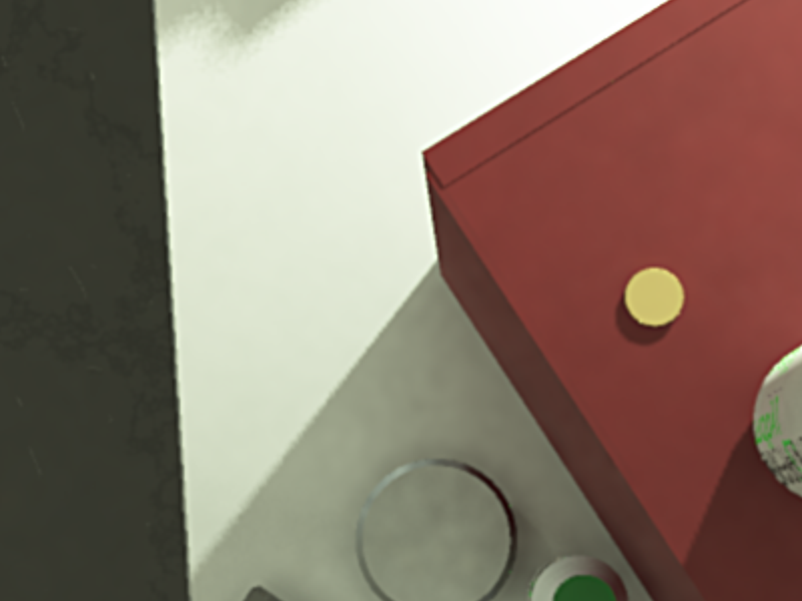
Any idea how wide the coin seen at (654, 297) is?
approximately 23 millimetres
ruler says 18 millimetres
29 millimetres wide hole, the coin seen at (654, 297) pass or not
yes
